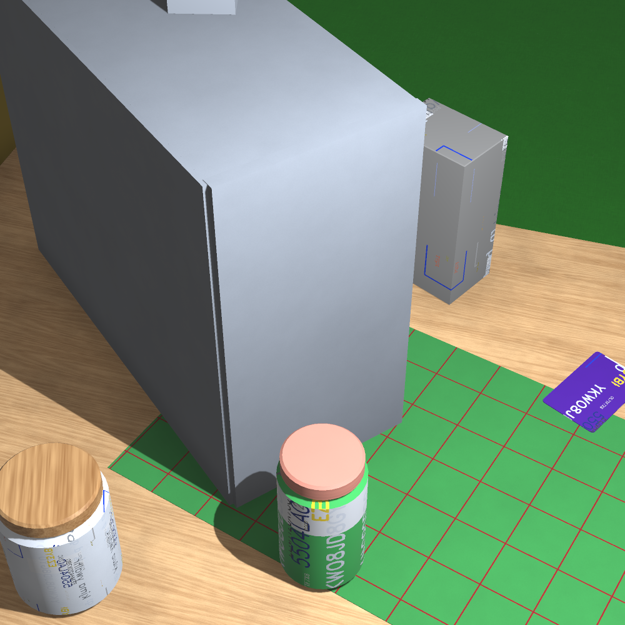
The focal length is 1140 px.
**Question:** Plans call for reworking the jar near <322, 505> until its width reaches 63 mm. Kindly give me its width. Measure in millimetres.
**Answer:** 64 mm

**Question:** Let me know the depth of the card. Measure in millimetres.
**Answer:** 1009 mm

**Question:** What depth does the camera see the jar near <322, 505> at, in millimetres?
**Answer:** 790 mm

